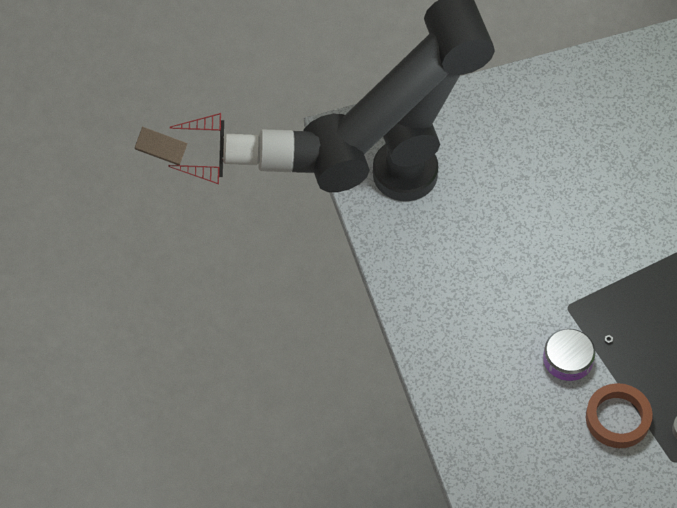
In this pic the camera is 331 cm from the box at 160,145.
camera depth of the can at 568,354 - 341 cm.
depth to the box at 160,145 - 331 cm.
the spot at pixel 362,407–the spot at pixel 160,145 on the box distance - 136 cm.
